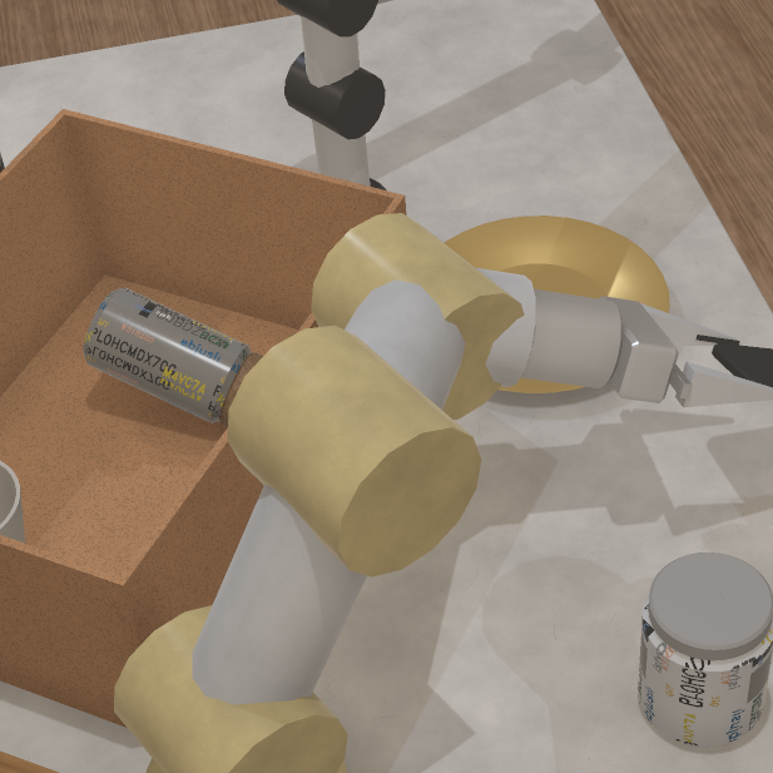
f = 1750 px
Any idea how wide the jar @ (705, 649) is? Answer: 8.3 cm or so.
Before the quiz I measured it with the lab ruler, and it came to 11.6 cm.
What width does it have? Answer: 11.6 cm
